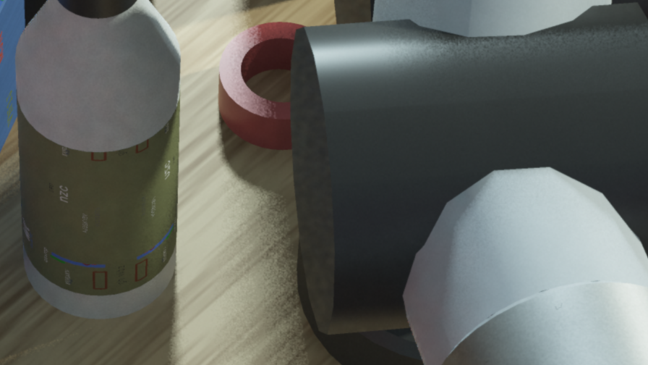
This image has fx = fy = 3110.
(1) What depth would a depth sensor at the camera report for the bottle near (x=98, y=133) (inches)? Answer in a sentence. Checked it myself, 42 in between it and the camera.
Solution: The answer is 42 in.
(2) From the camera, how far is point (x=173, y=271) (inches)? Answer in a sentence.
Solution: The depth is 46 in.
